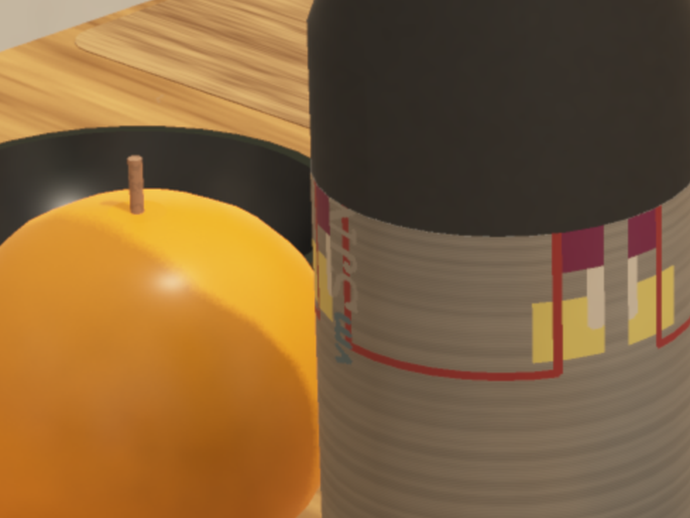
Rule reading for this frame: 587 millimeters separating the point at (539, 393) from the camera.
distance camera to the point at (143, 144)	802 millimeters
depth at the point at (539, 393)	587 millimeters
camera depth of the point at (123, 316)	673 millimeters
